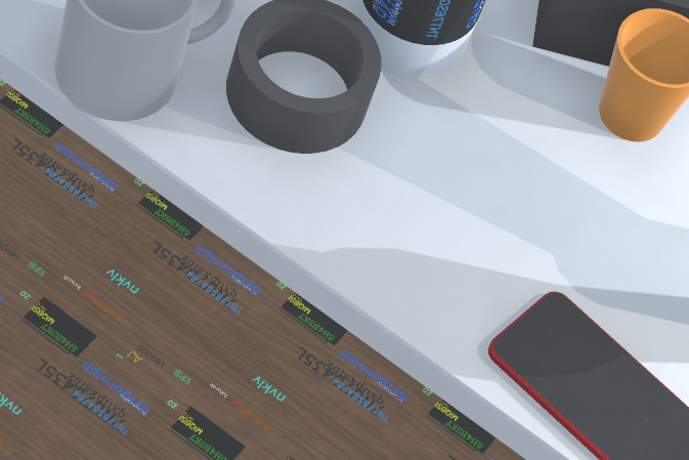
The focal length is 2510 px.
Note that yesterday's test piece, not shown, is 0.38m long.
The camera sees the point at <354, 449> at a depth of 2.4m.
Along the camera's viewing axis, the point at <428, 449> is 2.42m out.
